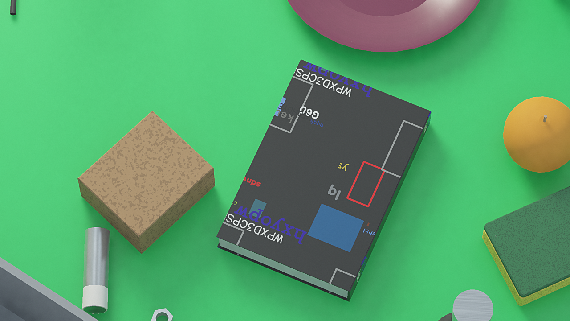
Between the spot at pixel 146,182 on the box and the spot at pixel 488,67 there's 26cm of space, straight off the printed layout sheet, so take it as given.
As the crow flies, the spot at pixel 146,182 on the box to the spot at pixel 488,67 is 26cm.
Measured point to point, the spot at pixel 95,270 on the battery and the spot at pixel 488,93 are 30cm apart.
